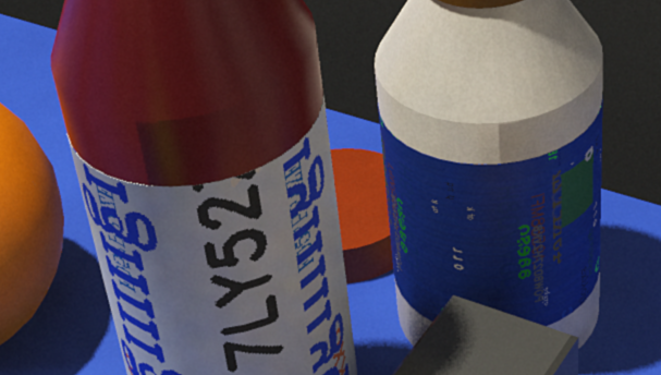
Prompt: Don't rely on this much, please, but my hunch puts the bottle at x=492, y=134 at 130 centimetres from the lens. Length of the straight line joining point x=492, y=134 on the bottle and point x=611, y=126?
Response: 29.1 centimetres

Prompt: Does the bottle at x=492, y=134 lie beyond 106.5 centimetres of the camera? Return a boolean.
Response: False

